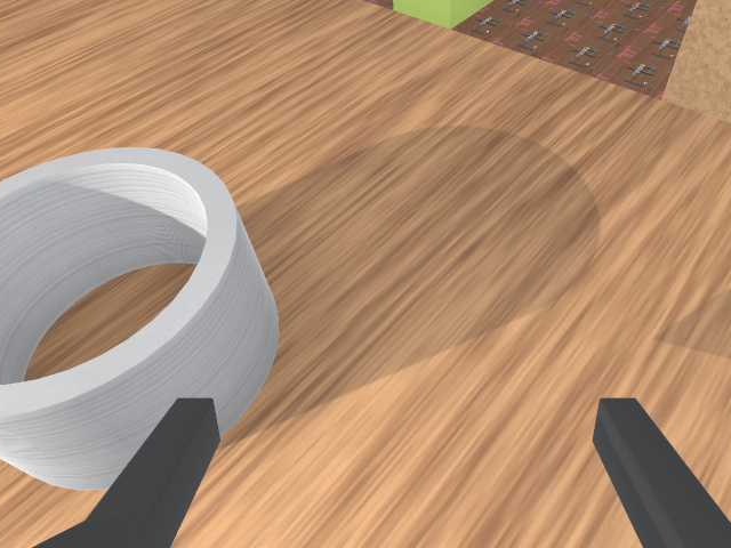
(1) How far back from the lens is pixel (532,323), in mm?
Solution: 171
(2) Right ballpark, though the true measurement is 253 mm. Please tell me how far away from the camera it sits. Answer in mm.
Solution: 253
